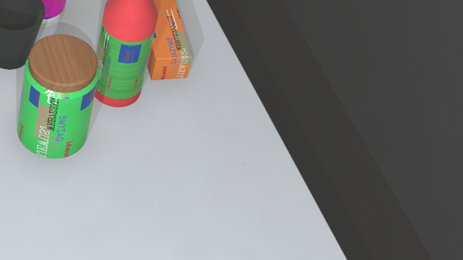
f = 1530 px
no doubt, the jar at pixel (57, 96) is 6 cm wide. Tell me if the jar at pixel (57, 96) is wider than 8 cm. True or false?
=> False
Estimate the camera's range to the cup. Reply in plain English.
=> The cup has a depth from the camera of 132 cm.
